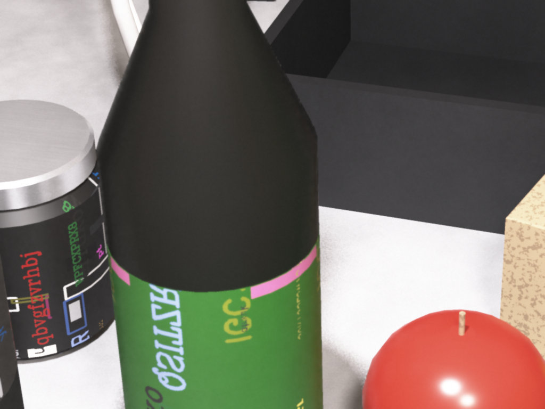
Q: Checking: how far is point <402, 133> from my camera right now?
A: That's 31 in.
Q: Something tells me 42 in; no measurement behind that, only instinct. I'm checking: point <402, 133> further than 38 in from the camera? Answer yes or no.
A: No
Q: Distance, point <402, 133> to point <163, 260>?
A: Somewhere around 12 in.
